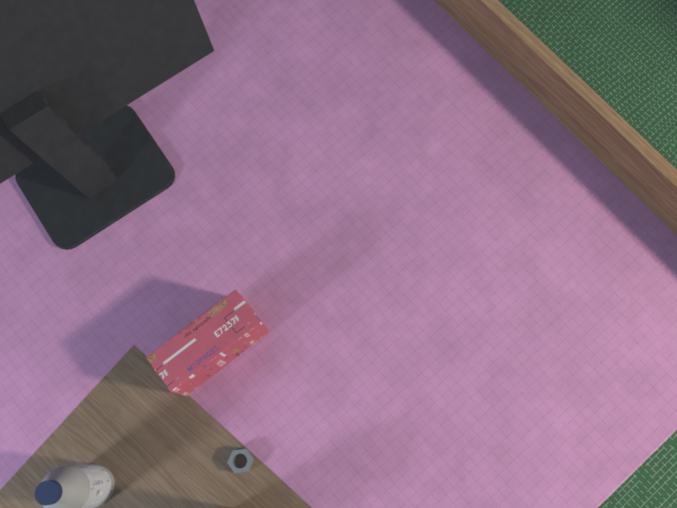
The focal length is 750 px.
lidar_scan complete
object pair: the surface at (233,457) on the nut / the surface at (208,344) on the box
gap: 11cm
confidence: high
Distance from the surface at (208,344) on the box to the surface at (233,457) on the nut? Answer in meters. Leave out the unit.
0.11
